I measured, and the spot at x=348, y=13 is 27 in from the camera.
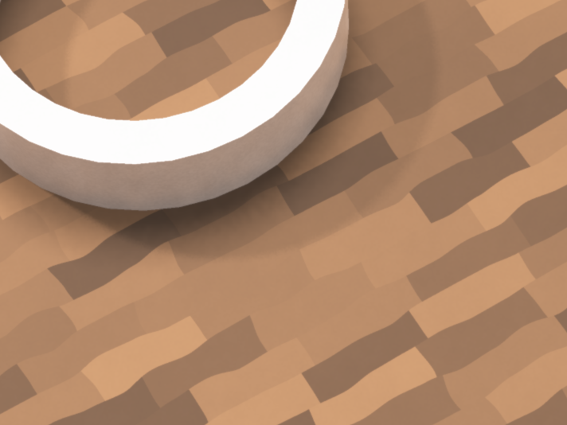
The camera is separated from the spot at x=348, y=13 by 27 in.
